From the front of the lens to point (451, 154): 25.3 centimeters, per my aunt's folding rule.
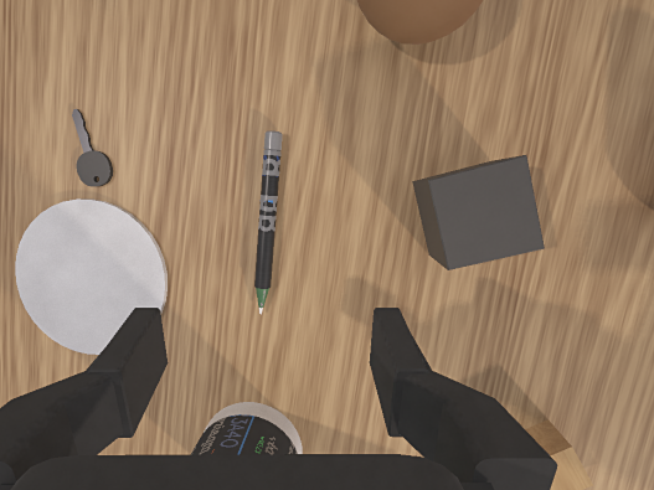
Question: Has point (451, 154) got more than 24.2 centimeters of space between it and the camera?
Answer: Yes

